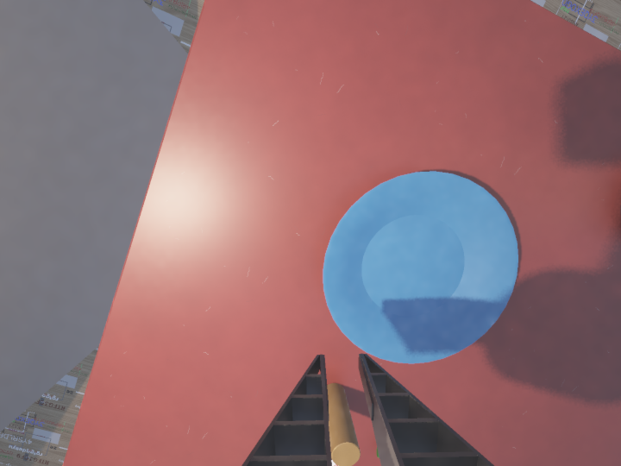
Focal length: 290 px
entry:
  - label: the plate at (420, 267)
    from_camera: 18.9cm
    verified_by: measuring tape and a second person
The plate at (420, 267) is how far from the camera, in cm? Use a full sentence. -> The plate at (420, 267) sits 18.9cm from the camera.
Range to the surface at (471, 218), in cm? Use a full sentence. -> The distance between the lens and the surface at (471, 218) is 17.9cm.
